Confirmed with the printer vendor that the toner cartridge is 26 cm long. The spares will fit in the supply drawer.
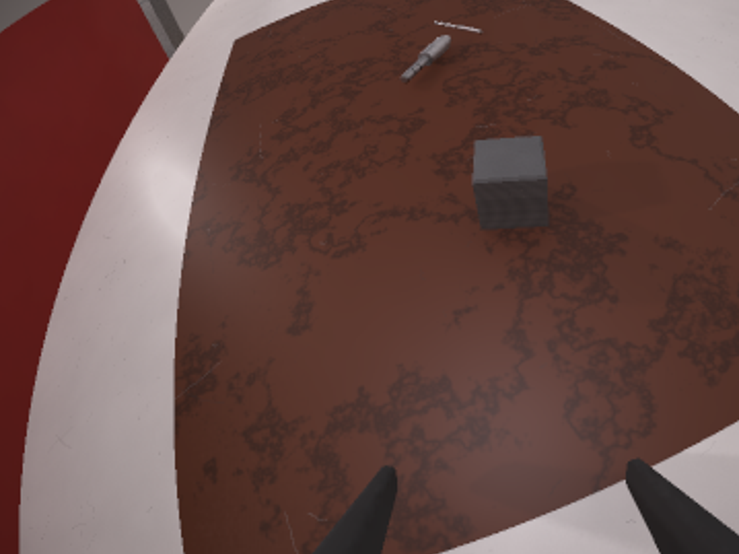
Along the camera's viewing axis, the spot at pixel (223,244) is 23.8 cm out.
